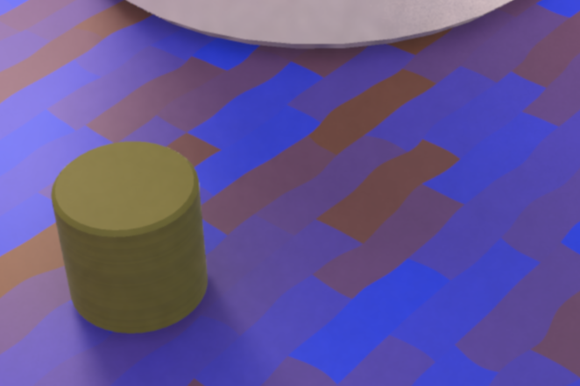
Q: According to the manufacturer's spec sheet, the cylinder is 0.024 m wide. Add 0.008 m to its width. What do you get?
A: That would be 0.032 m.
